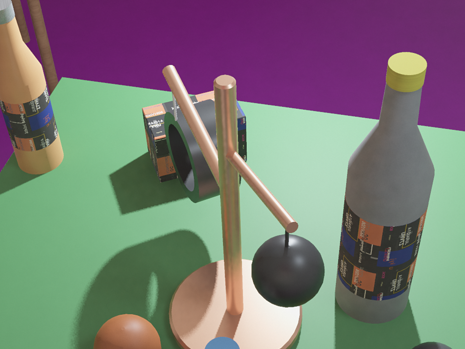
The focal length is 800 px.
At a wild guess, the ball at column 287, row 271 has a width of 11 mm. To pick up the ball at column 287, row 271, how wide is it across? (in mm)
55 mm
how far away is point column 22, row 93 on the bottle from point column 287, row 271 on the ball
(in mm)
462 mm
